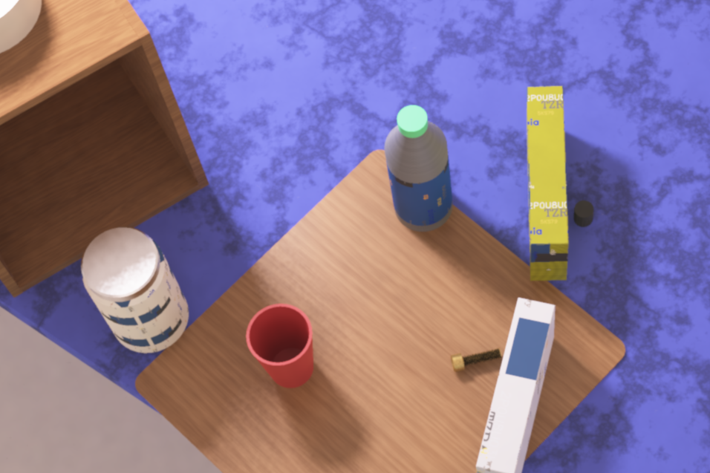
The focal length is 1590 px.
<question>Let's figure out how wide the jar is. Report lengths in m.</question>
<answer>0.08</answer>
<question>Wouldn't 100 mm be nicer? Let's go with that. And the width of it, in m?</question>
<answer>0.08</answer>
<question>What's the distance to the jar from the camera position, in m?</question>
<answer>1.59</answer>
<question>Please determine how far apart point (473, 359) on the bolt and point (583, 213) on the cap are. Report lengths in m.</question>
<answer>0.2</answer>
